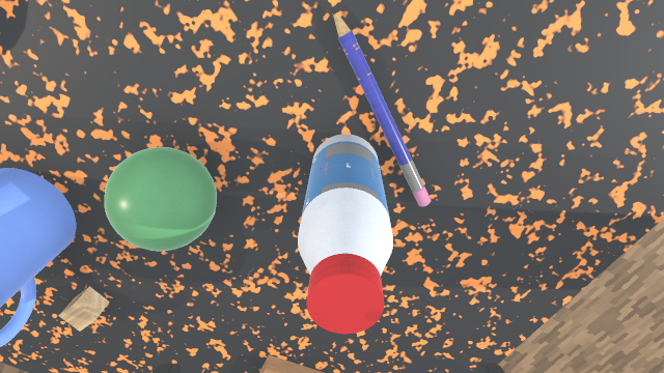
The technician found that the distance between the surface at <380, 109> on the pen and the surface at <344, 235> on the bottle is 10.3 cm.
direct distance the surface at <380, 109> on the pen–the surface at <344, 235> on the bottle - 10.3 cm.
